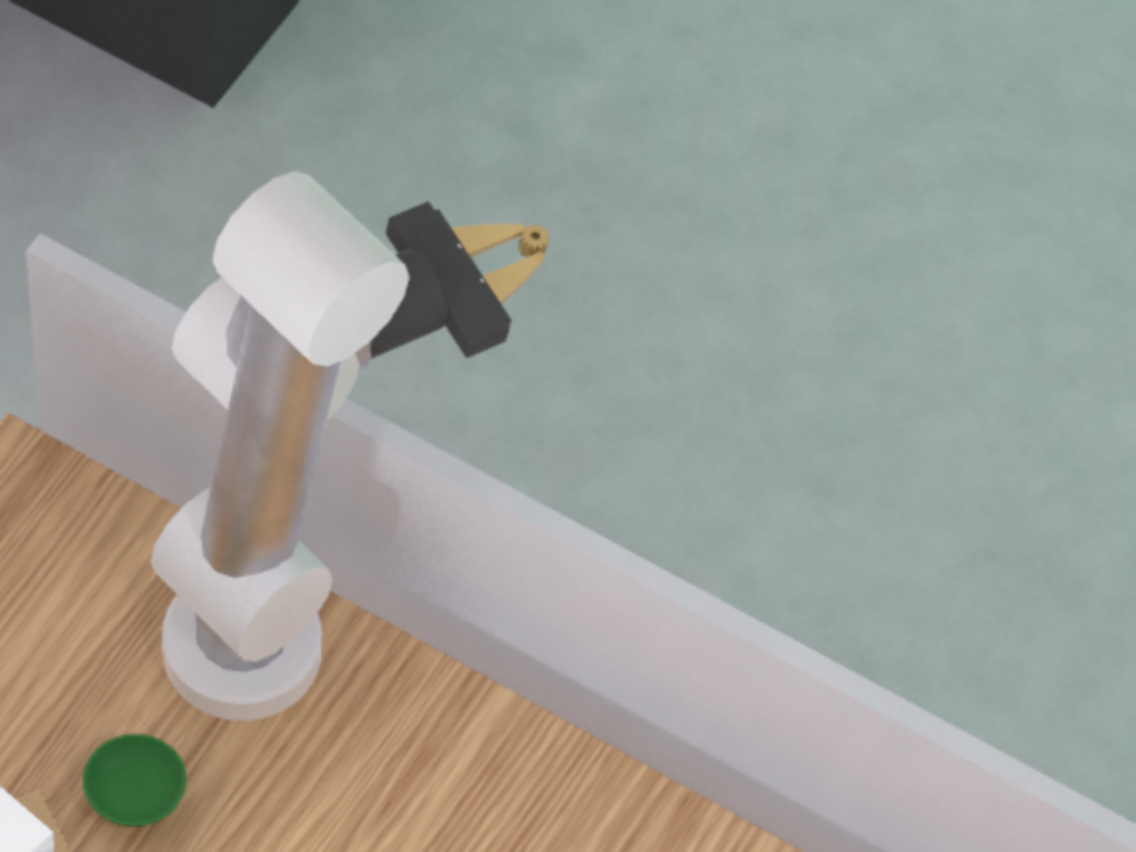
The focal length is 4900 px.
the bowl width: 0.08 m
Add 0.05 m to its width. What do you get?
0.13 m.

